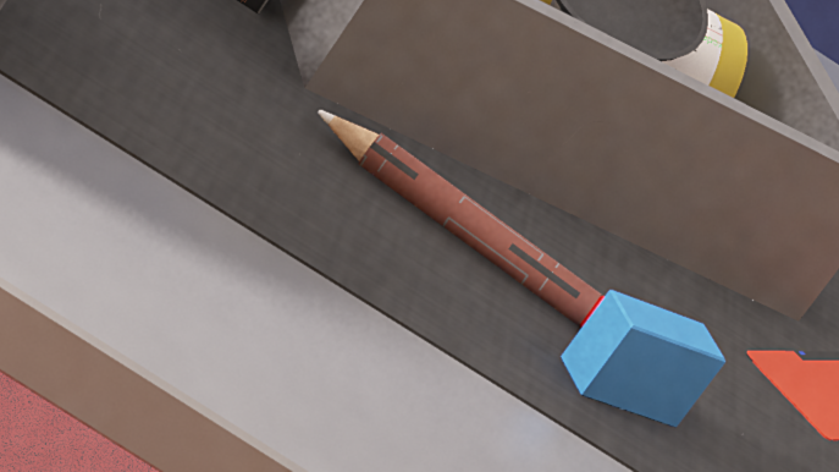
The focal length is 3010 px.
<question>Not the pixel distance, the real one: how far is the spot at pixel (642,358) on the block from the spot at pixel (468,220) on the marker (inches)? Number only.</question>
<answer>3.8</answer>
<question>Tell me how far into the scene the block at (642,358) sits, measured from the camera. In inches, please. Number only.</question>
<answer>44.8</answer>
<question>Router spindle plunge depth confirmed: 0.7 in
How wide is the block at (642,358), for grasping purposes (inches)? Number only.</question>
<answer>2.1</answer>
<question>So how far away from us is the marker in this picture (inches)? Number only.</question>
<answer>46.7</answer>
